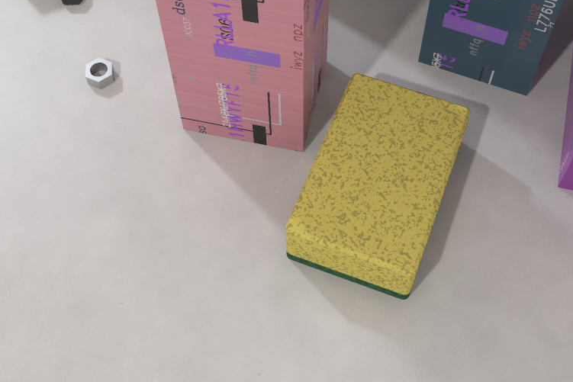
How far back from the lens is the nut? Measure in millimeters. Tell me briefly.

550 mm.

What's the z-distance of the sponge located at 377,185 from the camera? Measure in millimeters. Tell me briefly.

468 mm from the camera.

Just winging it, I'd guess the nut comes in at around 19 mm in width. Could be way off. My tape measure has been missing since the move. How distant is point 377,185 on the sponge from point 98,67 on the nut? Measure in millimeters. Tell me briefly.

Estimated: 198 mm.

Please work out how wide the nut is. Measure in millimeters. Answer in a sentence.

My estimate is 17 mm.

